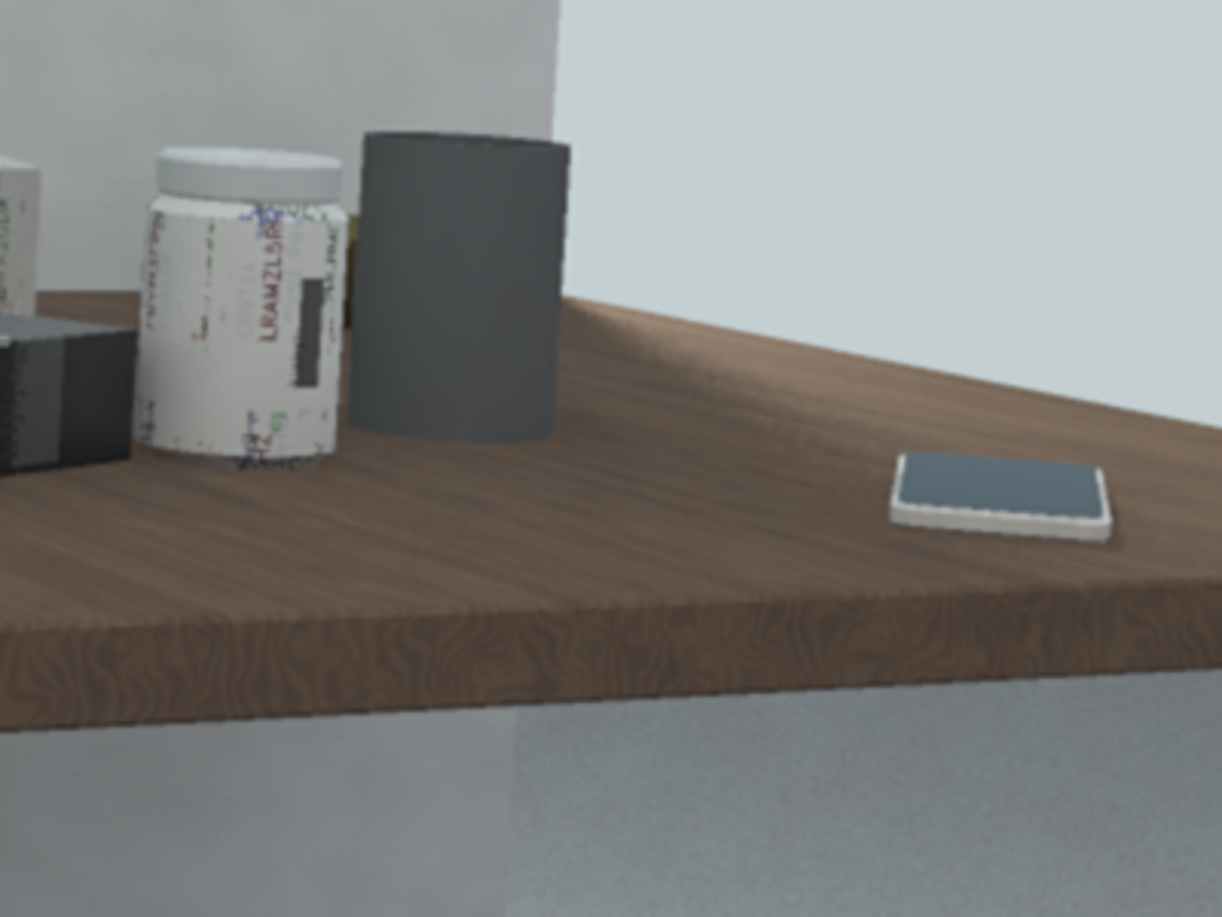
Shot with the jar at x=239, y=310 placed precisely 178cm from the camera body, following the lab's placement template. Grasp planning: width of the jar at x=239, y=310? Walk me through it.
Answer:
Distance = 178.0 cm (from the question)
Endpoints: (143, 304), (341, 315)
Size in the image = √((341 - 143)² + (315 - 304)²) = 198 px
Focal length ≈ 4220 px
Real size = distance × size in the image / focal length = 178.0 × 198 / 4220 = 8.4 cm
